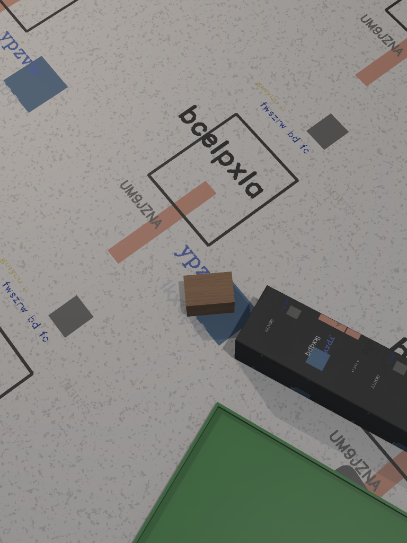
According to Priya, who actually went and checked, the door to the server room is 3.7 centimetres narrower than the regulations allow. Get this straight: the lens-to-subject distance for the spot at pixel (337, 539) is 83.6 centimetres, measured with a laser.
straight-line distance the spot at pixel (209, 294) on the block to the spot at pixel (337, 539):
27 centimetres
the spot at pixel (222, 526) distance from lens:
84.3 centimetres
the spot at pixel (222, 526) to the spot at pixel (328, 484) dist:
11.1 centimetres
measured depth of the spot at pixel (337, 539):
83.6 centimetres
